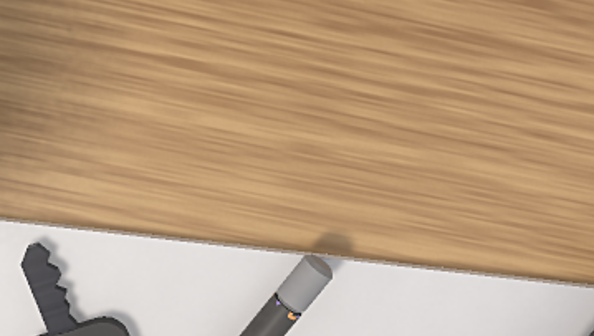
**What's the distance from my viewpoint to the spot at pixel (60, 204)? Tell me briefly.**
Close to 23 centimetres.

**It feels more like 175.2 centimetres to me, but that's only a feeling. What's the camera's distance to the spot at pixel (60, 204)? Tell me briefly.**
It's roughly 23 centimetres from the lens.

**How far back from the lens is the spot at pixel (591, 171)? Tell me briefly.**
Maybe 23.6 centimetres.

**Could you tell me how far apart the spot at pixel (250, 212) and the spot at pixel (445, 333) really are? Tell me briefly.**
They're about 5.1 centimetres apart.

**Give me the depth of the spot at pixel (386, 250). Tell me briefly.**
The depth is 23.8 centimetres.

